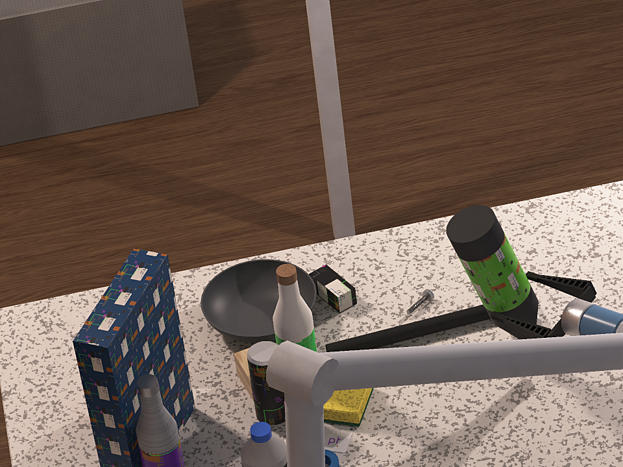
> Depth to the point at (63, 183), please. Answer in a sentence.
The camera depth at the point at (63, 183) is 5.56 metres.
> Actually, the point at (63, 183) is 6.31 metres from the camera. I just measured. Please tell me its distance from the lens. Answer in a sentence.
Along the camera's viewing axis, the point at (63, 183) is 6.31 metres out.
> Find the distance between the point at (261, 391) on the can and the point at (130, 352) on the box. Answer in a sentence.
The point at (261, 391) on the can and the point at (130, 352) on the box are 0.29 metres apart.
